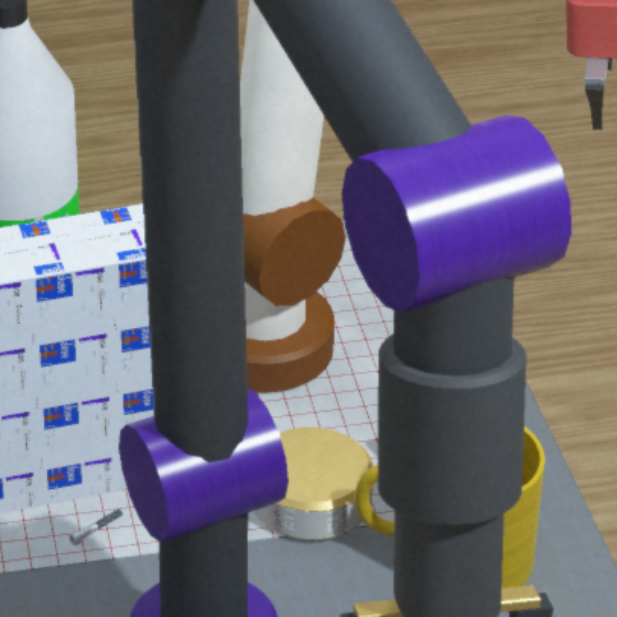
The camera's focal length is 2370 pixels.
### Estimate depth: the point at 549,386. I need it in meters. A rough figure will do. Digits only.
3.13

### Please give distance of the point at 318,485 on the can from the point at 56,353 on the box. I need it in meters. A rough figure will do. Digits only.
0.2

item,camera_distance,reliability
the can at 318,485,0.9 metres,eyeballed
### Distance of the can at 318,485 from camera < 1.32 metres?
No

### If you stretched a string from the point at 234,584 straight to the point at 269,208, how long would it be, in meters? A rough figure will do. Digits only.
0.31

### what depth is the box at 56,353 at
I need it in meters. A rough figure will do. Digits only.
1.57

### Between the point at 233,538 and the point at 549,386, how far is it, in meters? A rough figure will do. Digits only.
1.72

